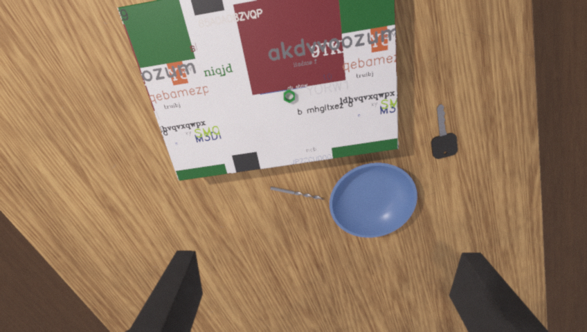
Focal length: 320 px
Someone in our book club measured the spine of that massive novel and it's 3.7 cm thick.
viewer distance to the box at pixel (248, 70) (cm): 26.8
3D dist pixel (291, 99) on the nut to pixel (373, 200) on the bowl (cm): 16.1
